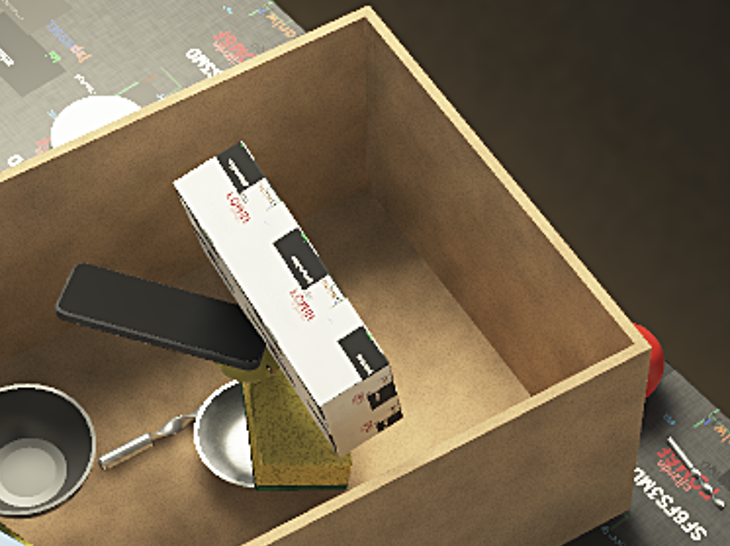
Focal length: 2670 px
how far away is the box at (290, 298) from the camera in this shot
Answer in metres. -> 1.9 m
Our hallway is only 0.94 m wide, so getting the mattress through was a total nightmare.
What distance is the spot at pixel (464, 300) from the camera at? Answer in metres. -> 2.23 m
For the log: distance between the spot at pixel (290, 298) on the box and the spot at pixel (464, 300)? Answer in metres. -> 0.36 m
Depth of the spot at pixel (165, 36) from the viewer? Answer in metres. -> 2.44 m
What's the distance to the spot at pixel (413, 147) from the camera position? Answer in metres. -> 2.18 m
